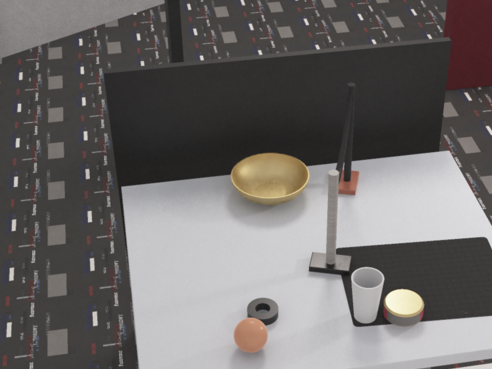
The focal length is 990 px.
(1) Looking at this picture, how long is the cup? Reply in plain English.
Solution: 0.12m or so.
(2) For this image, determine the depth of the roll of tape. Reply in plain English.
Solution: It's roughly 2.12m from the lens.
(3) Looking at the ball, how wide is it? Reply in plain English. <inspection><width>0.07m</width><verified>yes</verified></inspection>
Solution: According to the information above, 0.07m.
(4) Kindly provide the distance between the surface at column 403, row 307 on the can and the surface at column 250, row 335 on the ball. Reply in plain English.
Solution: It comes to 0.34m.
